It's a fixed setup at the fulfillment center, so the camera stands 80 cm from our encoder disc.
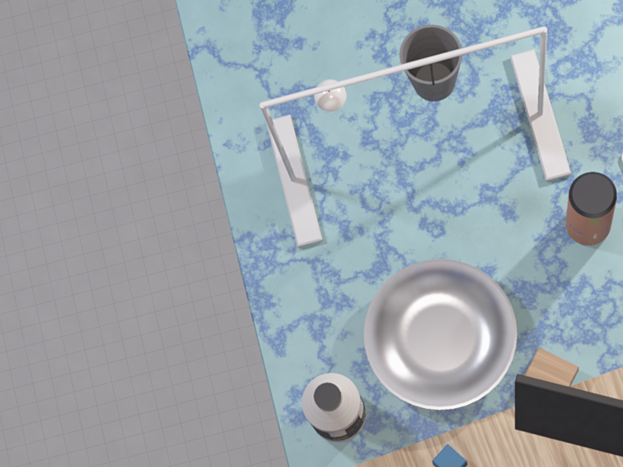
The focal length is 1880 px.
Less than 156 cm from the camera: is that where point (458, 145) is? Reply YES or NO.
NO
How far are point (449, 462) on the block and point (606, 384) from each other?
20 cm
